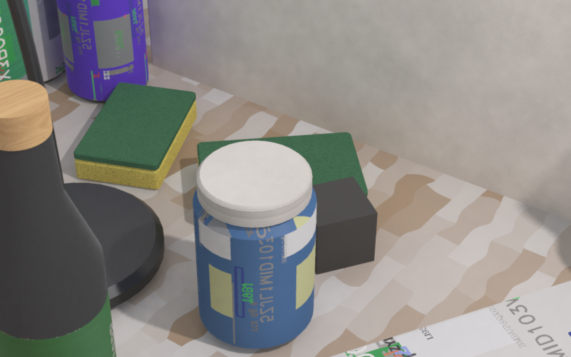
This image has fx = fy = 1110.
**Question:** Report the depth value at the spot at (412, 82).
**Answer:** 0.79 m.

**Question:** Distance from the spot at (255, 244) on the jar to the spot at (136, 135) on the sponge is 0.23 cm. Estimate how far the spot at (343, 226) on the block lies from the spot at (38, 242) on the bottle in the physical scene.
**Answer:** 0.258 m.

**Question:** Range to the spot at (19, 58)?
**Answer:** 0.745 m.

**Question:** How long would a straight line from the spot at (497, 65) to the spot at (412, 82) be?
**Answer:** 0.071 m.

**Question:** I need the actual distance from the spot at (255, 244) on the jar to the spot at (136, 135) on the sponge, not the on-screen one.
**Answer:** 0.23 cm can't be right. It looks like about 0.226 m.

